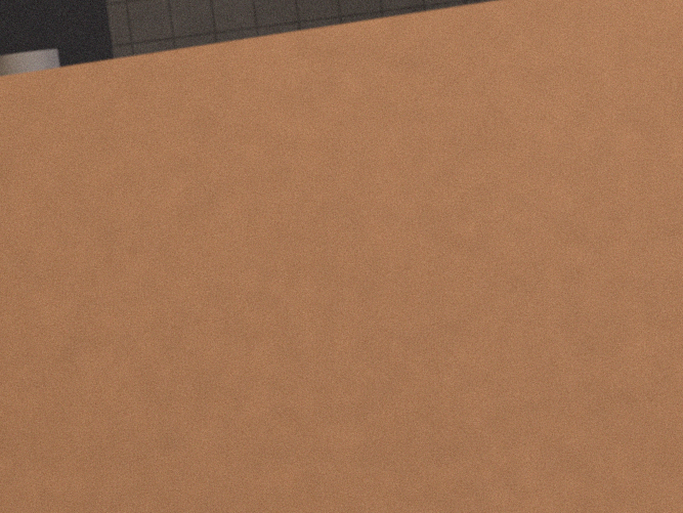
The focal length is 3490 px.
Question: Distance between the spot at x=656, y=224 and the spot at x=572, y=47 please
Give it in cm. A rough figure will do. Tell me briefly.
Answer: About 6 centimetres apart.

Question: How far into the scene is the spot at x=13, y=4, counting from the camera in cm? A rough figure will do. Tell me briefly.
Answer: Estimated at 210 centimetres.

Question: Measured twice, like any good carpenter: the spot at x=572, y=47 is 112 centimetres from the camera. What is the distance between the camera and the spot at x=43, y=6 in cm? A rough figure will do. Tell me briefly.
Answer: Depth: 222 centimetres.

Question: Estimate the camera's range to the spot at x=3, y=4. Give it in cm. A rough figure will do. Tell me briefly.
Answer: 219 centimetres.

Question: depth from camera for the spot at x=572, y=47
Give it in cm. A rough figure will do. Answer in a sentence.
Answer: It's 112 centimetres.

